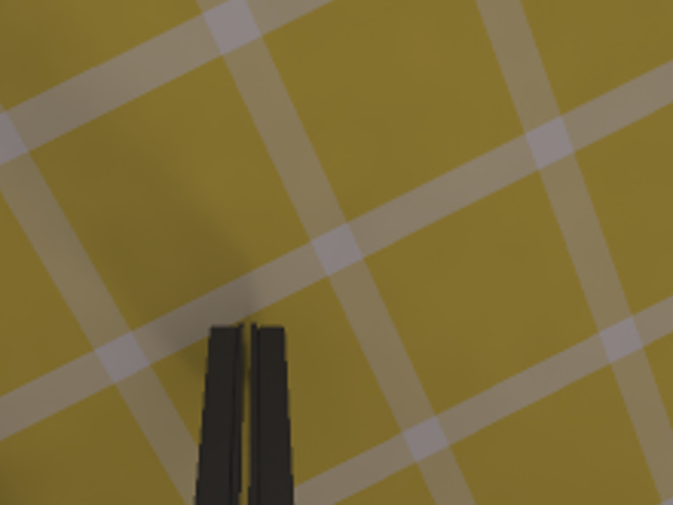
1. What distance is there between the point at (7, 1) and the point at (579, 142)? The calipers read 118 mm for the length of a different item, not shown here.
75 mm
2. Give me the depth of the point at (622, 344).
105 mm
